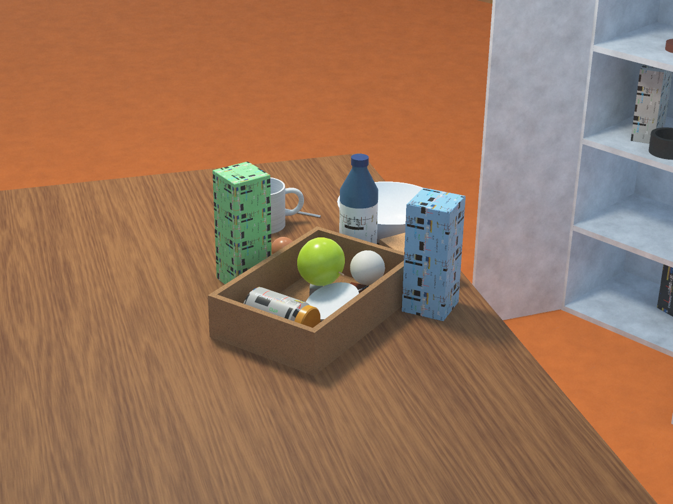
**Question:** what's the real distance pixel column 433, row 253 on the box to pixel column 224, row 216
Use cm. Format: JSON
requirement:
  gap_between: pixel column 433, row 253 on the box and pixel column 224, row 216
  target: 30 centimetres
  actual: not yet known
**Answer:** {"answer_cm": 35}

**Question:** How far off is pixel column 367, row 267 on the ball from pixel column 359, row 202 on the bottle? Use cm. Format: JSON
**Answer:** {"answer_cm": 15}

